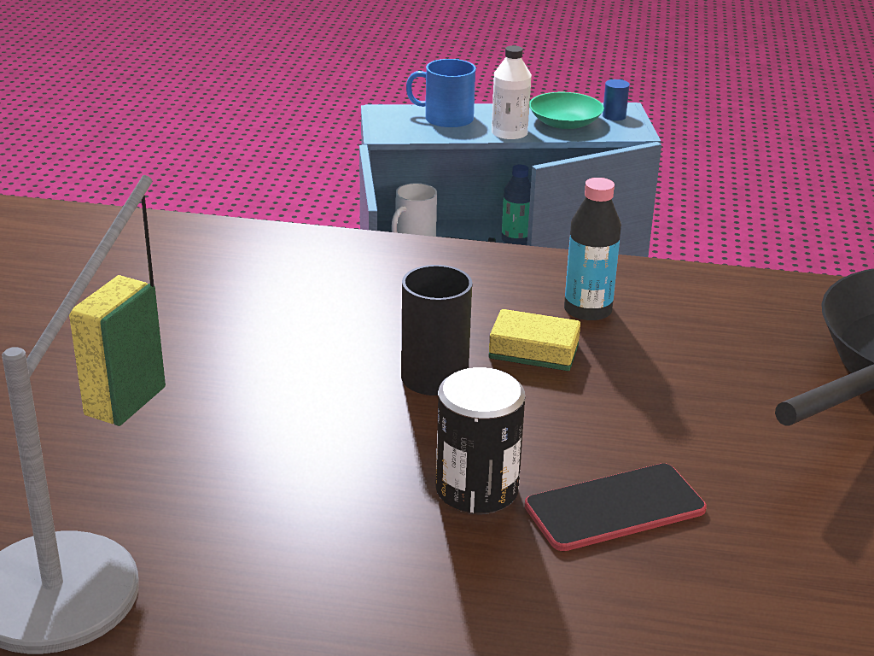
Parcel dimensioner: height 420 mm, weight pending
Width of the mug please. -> about 65 mm
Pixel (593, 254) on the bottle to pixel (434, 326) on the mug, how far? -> about 224 mm
